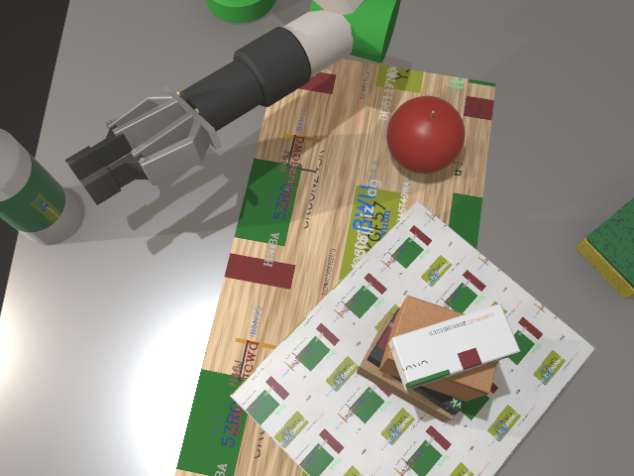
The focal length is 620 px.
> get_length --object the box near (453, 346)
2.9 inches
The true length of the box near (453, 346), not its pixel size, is 2.9 inches.
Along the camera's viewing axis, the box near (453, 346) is 15 inches out.
